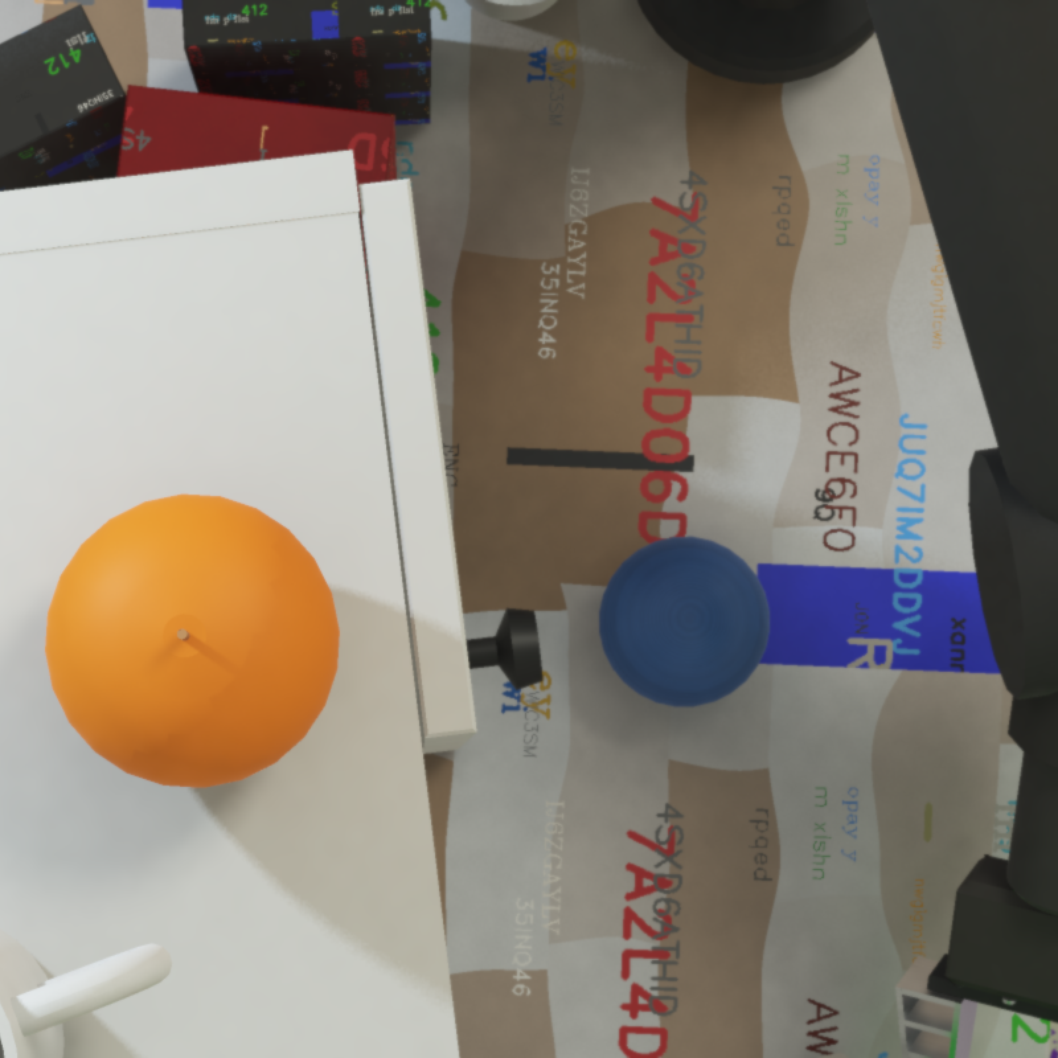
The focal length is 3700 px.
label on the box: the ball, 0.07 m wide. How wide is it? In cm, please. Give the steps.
True size = 7.0 cm (your figure)
So the width is 7.0 cm.
